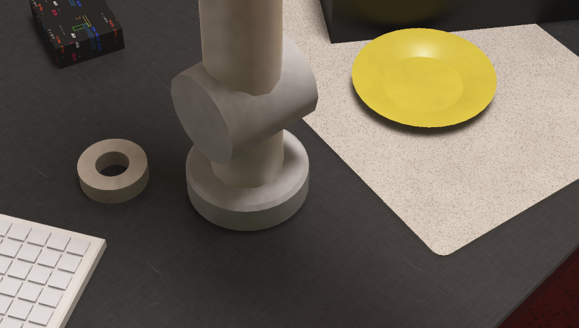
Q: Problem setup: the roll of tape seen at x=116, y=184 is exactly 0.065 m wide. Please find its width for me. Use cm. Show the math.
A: Physical size ≈ 6.5 cm (your figure)
So the width is 6.5 cm.
